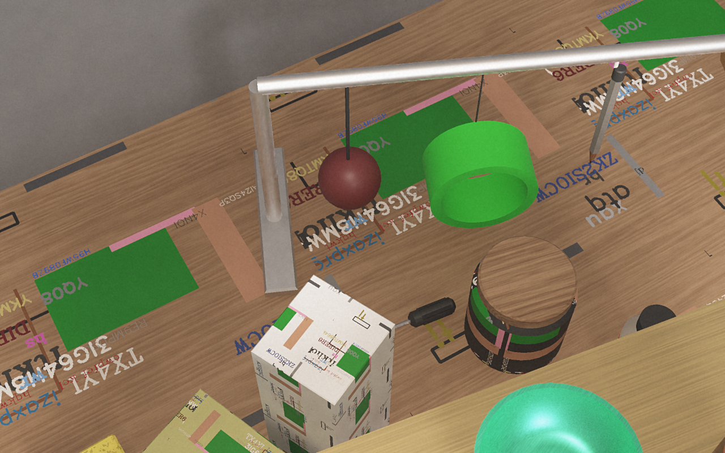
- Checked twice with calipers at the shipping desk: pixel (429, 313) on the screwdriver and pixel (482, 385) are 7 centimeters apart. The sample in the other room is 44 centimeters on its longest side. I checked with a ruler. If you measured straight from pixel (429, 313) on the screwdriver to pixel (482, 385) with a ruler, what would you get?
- 7 centimeters
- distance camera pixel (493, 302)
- 75.3 centimeters
